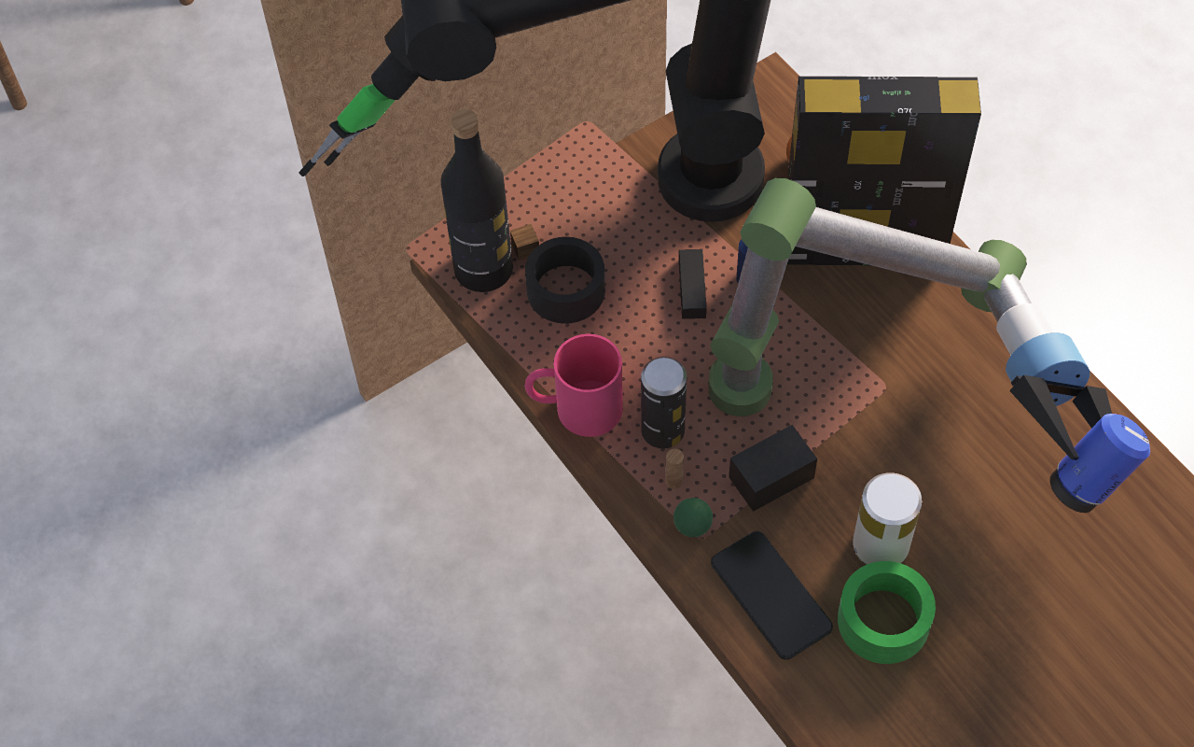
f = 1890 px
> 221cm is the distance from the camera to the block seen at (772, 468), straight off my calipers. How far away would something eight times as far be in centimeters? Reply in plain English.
It works out to 1768cm.
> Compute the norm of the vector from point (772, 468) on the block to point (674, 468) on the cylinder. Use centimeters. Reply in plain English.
11cm
